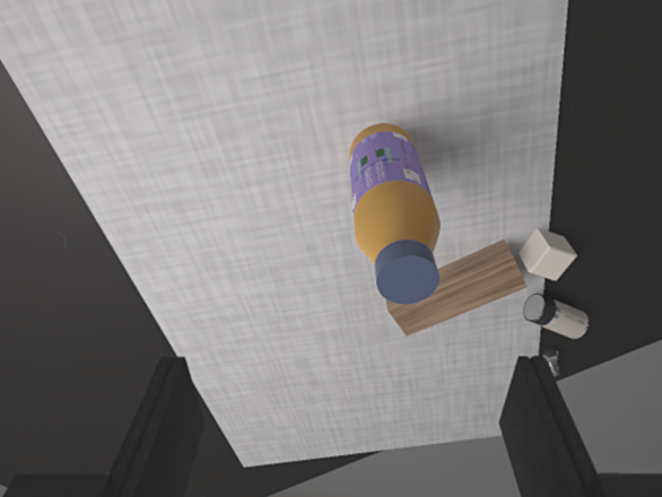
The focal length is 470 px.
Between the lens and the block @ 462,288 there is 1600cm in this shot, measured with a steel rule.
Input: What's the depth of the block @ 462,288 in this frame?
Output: About 38cm, going by the photo. Is 1600cm a typo?
